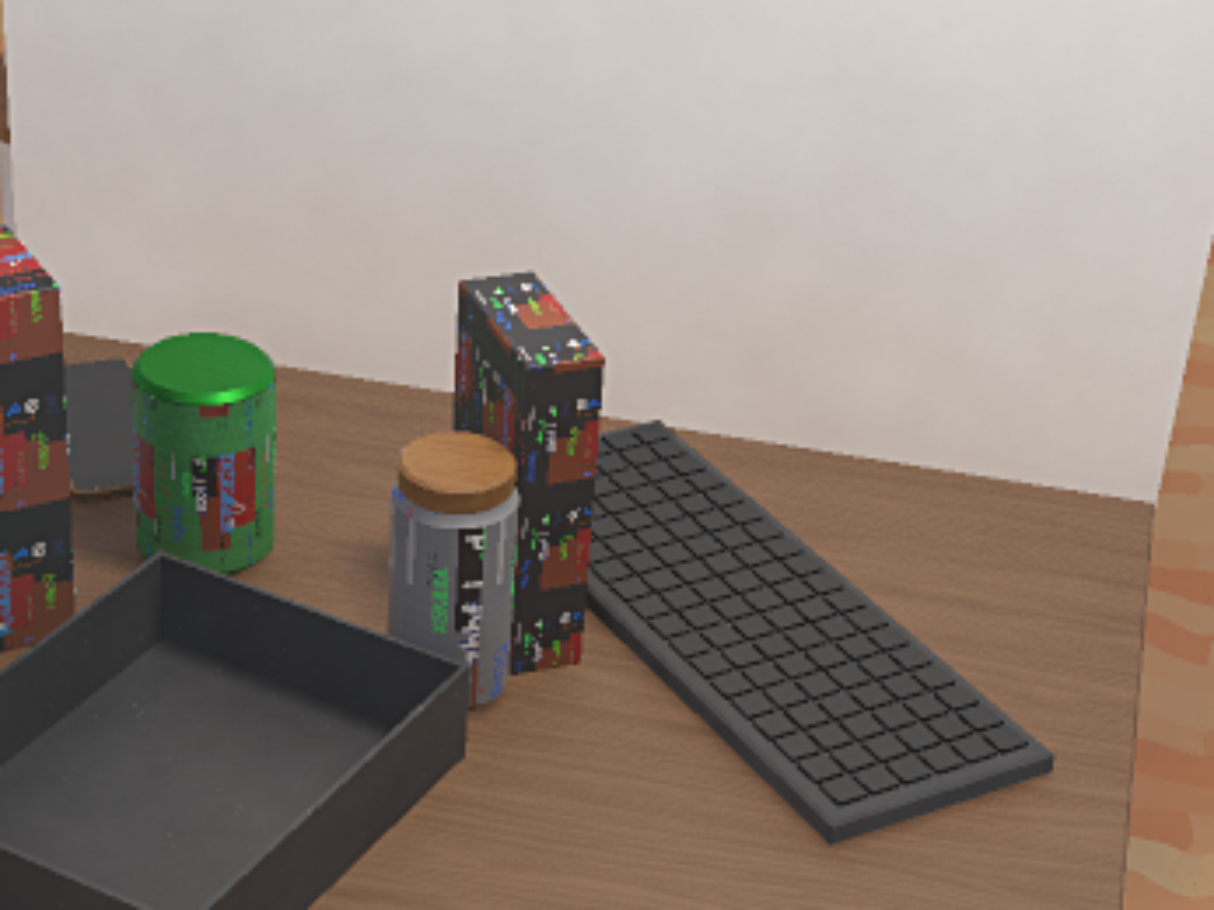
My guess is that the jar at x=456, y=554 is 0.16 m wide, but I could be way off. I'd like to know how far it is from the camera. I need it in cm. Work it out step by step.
Physical size ≈ 5.8 cm
Opposite edges: (390, 570), (512, 570)
Size in pixels = 512 − 390 = 122 px
Focal length ≈ 2750 px
Depth = focal length × physical size ÷ size in pixels = 2750 × 5.8 ÷ 122 = 130.7 cm
